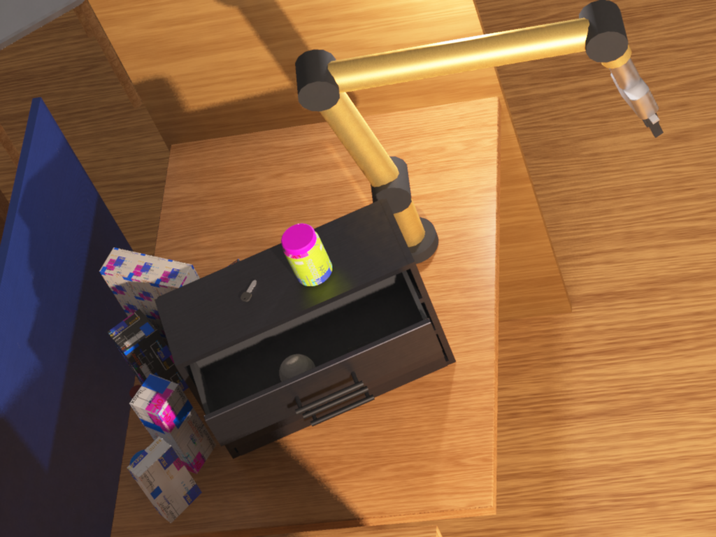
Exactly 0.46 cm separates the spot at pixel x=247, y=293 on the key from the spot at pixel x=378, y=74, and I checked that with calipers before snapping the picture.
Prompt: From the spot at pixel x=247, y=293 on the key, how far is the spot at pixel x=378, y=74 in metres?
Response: That 0.46 cm doesn't fit this picture. I'd estimate 0.46 m.

